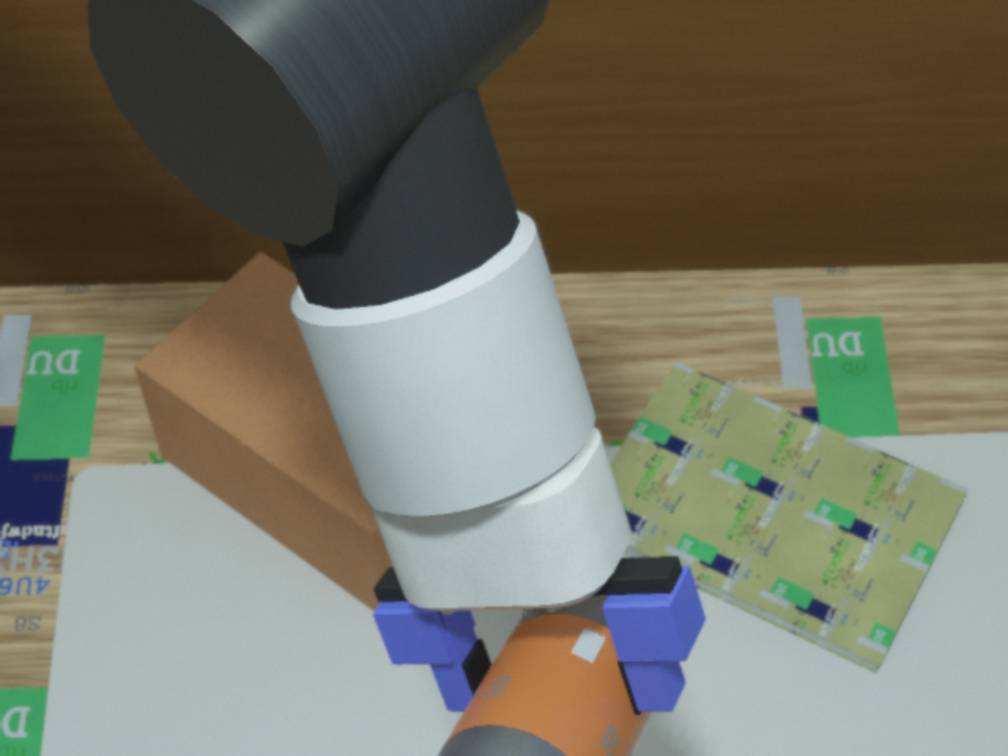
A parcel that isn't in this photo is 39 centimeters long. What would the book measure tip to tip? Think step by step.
Distance from the camera ≈ 100.1 cm
Edge pixels: (626, 440), (922, 581)
Size in pixels = √((922 - 626)² + (581 - 440)²) = 328 px
Focal length ≈ 1900 px
Physical size = distance from the camera · size in pixels / focal length = 100.1 · 328 / 1900 = 17.3 cm
